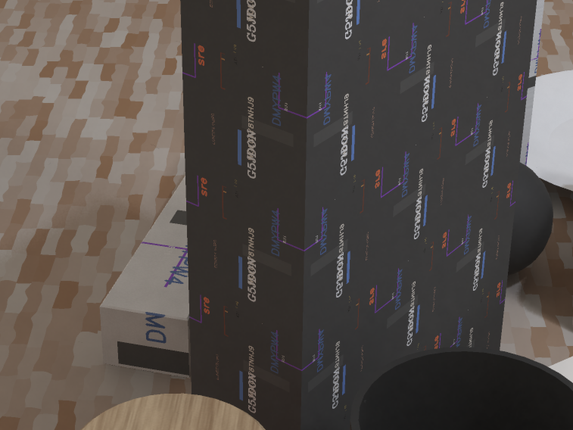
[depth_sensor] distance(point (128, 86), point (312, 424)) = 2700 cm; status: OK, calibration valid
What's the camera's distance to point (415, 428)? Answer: Close to 57 cm.
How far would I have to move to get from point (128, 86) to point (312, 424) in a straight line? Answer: 2700 cm can't be right. It looks like about 45.5 cm.
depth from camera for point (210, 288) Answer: I'd estimate 57.7 cm.
